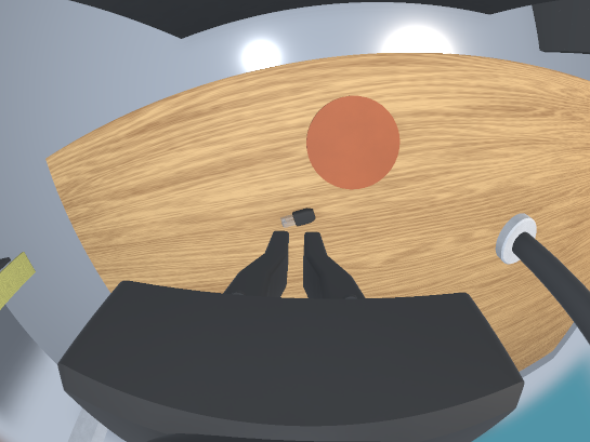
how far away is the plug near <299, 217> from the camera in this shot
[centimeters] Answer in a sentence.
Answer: The plug near <299, 217> sits 29.3 cm from the camera.
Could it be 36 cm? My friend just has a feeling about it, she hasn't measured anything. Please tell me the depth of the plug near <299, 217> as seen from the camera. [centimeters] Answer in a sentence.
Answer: Relative to the camera, the plug near <299, 217> sits at a depth of 29.3 cm.
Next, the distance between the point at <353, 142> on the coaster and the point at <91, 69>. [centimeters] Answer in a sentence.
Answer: The Euclidean distance from the point at <353, 142> on the coaster to the point at <91, 69> measures 134.8 cm.
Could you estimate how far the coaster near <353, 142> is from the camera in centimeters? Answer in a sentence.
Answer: The range from the camera to the coaster near <353, 142> is 26 cm.
